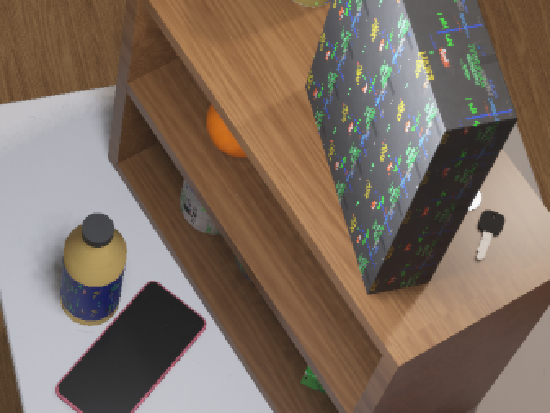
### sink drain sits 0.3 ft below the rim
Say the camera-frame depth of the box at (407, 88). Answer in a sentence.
Measured from the camera, the box at (407, 88) is 4.4 ft away.

